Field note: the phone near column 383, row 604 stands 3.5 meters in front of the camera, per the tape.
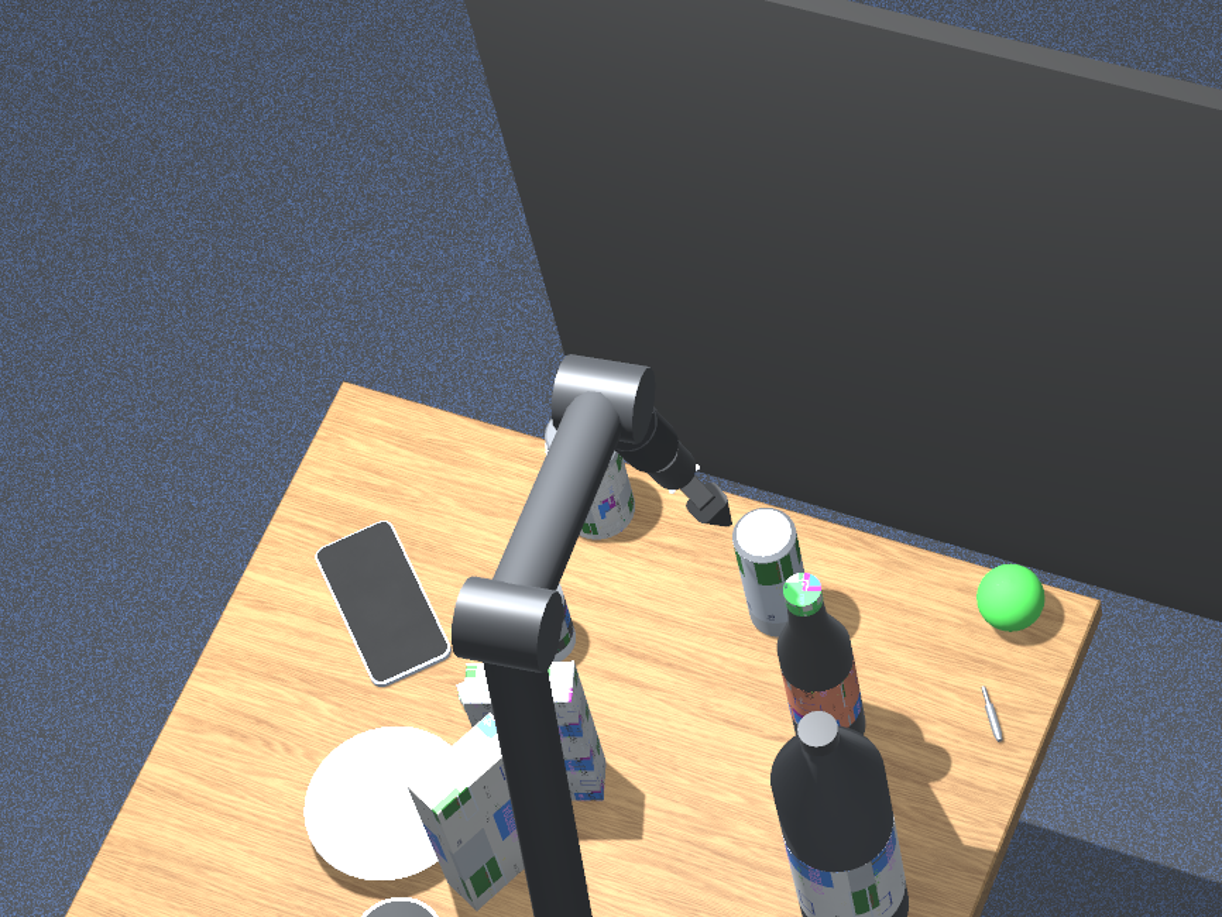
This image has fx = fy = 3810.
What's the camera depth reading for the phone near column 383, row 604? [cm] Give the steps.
Distance from the camera = 350.0 cm (given)
So the depth is 350.0 cm.
